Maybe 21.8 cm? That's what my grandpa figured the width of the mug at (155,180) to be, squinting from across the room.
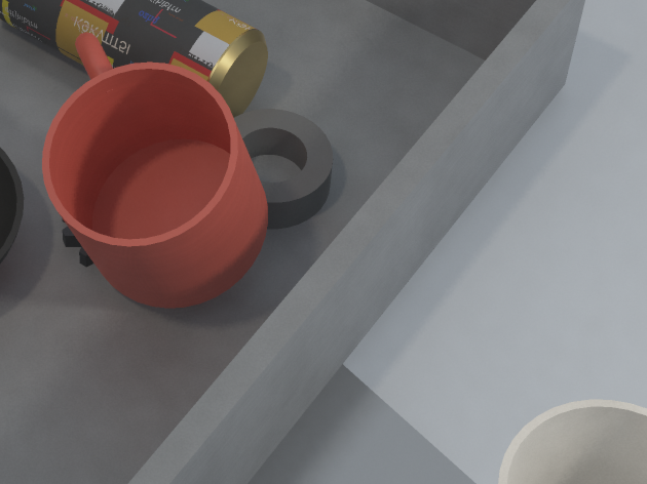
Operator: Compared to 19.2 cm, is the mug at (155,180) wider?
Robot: No.
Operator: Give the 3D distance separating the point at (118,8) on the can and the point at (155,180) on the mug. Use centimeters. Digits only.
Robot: 8.7
